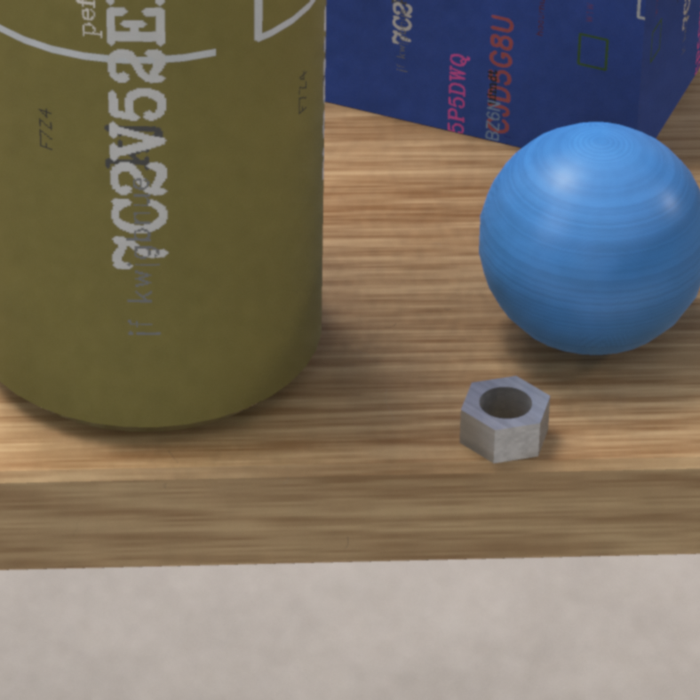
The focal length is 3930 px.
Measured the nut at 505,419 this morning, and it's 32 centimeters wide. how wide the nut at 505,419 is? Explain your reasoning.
32 centimeters can't be right, so I'll go by the picture.
Depth ~ 92.9 cm
Edge pixels: (460, 417), (548, 421)
Apparent size = sqrt((548 - 460)**2 + (421 - 417)**2) = 88 px
Real size = depth * apparent size / focal length = 92.9 * 88 / 3930 = 2.1 cm
